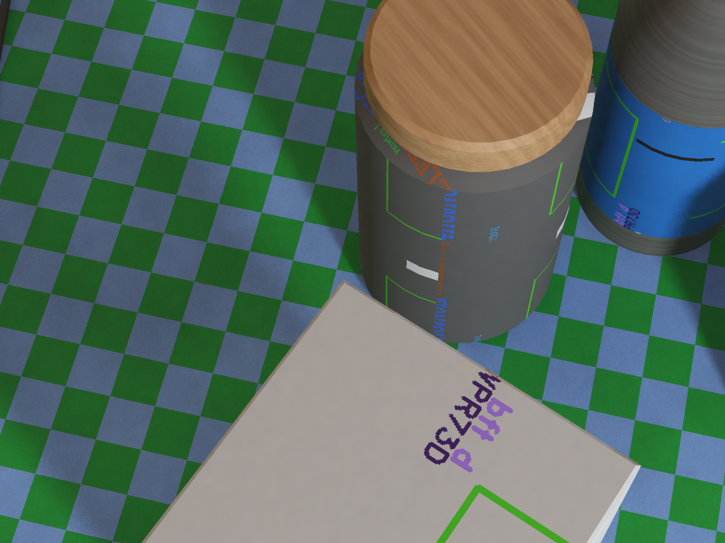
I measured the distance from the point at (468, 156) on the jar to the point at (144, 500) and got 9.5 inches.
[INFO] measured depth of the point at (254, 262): 28.5 inches
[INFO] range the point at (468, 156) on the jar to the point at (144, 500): 9.5 inches
